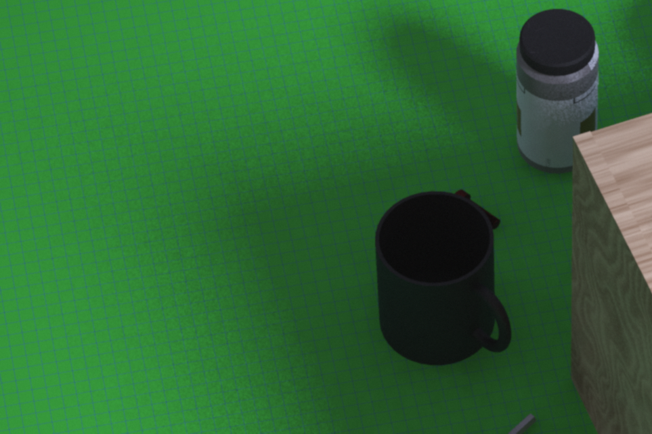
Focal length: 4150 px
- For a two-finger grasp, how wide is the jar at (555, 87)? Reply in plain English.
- Just about 6 cm.
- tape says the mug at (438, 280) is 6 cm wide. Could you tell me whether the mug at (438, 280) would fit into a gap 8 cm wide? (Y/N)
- Y.
